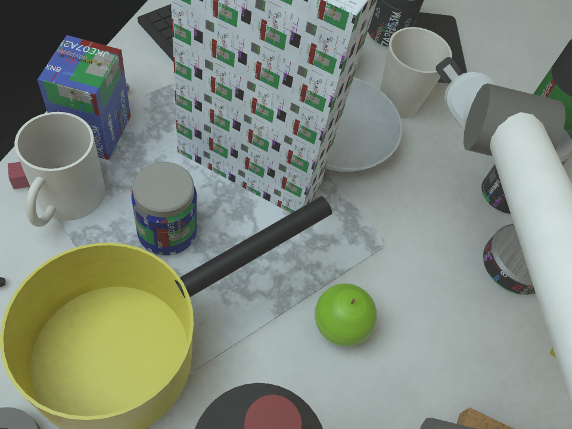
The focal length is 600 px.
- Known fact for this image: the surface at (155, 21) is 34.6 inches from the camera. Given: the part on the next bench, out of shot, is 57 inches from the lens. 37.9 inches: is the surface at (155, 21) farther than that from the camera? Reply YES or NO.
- NO
